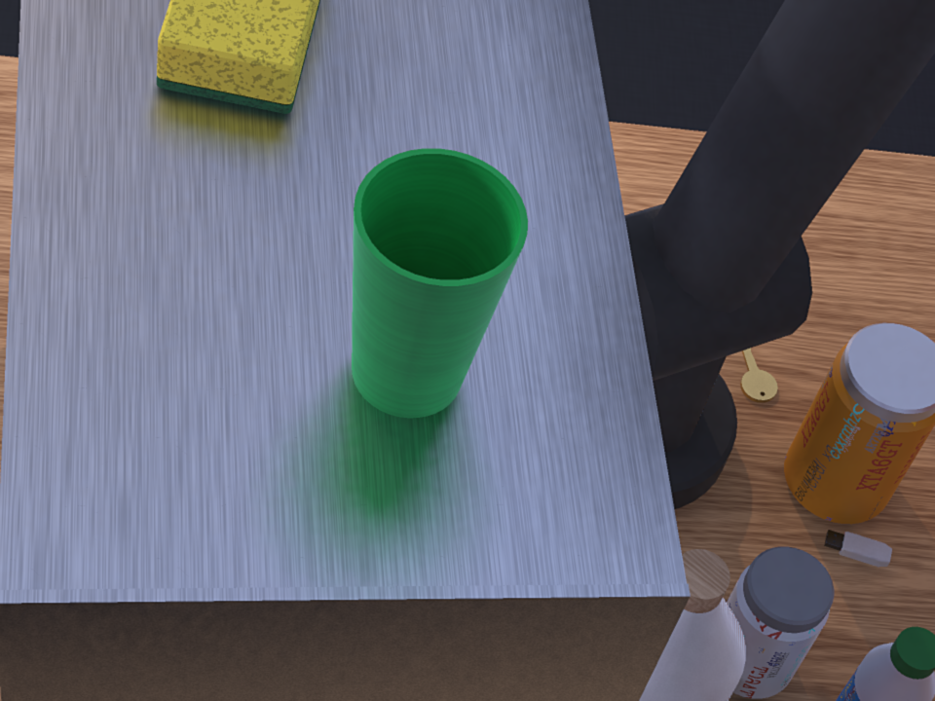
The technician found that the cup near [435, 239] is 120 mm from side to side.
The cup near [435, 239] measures 120 mm across.
